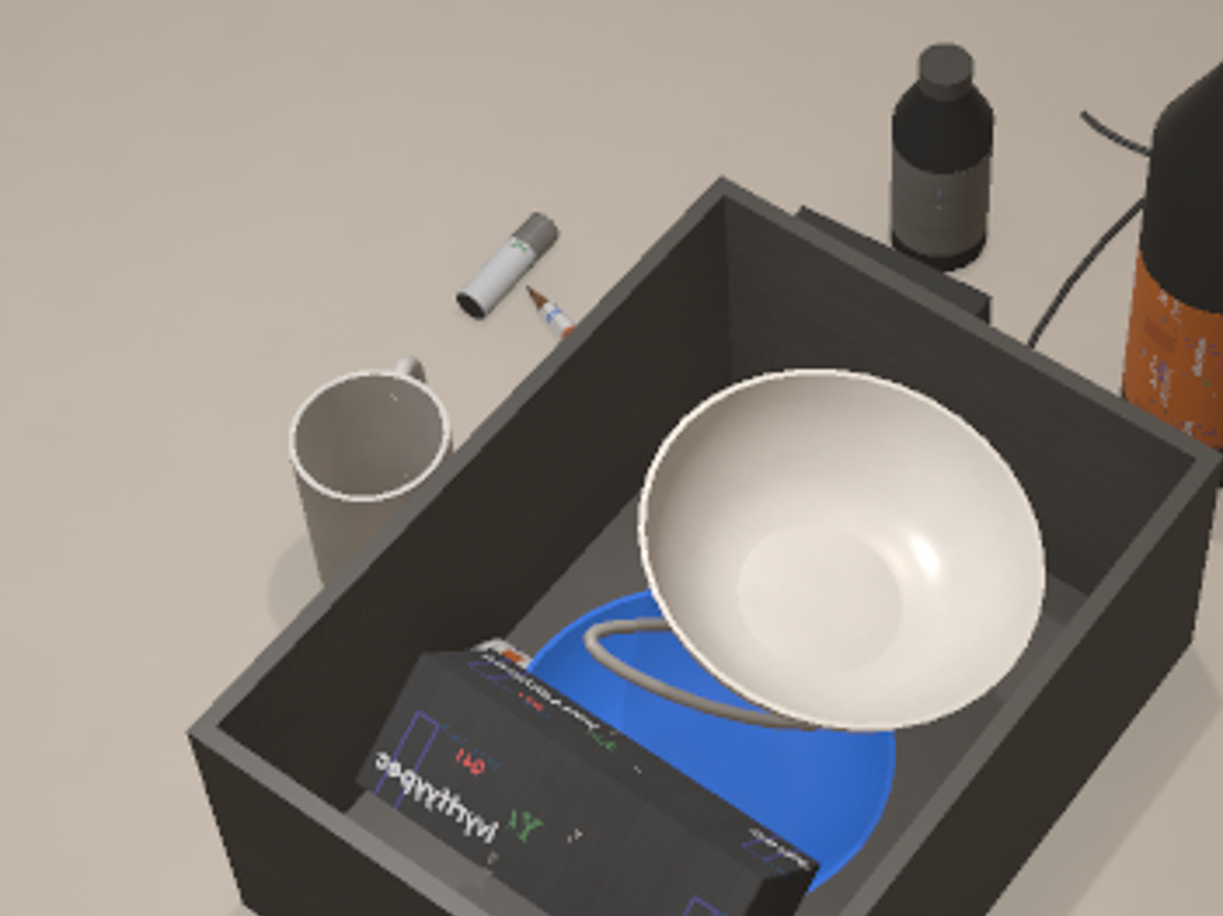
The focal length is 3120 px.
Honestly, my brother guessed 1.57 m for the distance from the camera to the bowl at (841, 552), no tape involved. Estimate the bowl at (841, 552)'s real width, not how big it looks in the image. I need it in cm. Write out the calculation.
Depth ≈ 146.6 cm
Edge pixels: (642, 550), (1040, 550)
Size in pixels = 1040 - 642 = 398 px
Physical size = depth × size in pixels / focal length = 146.6 × 398 / 3120 = 18.7 cm
